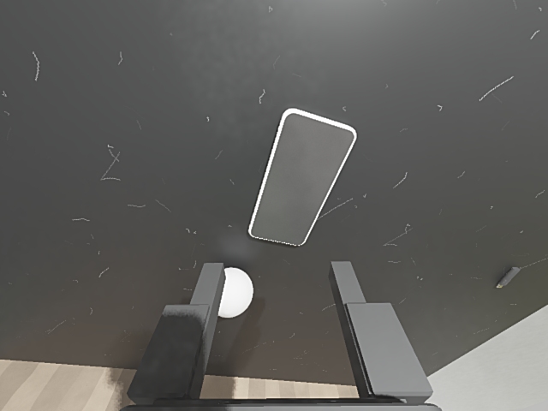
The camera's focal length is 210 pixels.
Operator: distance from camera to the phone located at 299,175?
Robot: about 0.206m
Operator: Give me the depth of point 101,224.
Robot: about 0.237m
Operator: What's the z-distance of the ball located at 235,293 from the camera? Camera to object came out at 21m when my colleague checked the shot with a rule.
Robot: I think there's been a mix-up: it looks like 0.24m, not 21m.
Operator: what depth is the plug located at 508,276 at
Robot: about 0.311m
